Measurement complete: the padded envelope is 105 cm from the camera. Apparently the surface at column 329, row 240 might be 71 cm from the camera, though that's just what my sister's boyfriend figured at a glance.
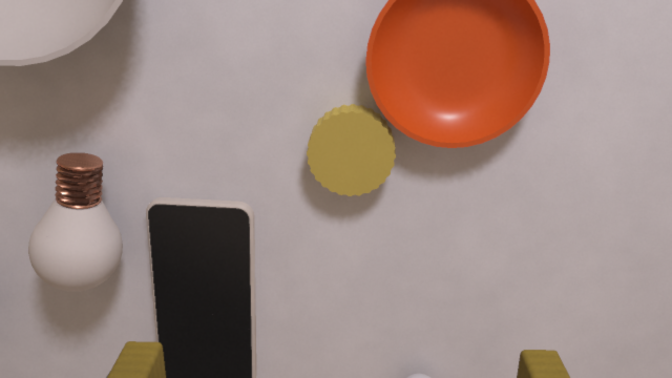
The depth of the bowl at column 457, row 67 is 35 cm.
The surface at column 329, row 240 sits 40 cm from the camera.
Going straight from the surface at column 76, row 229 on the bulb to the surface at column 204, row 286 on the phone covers 9 cm.
